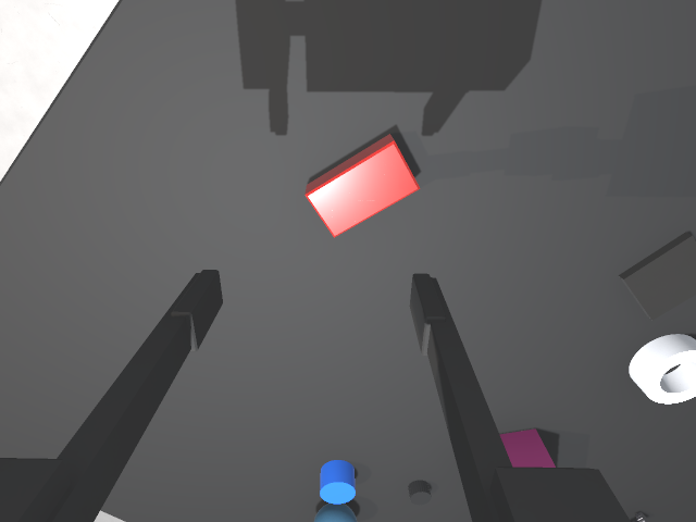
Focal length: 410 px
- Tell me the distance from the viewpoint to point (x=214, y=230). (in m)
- Somewhere near 0.264 m.
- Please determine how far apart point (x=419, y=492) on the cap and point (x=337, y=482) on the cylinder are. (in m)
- The distance is about 0.083 m.
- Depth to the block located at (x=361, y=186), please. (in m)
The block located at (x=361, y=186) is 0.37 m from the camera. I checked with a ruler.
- 0.37 m.
